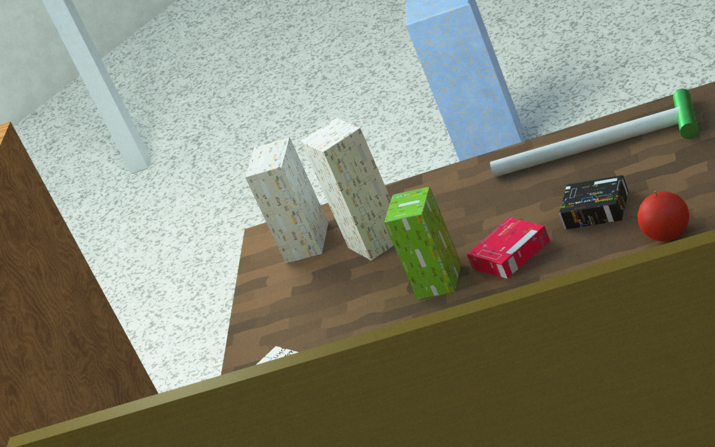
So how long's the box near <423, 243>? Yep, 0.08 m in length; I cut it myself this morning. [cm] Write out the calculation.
Physical size ≈ 8.0 cm (as stated)
So the length is 8.0 cm.
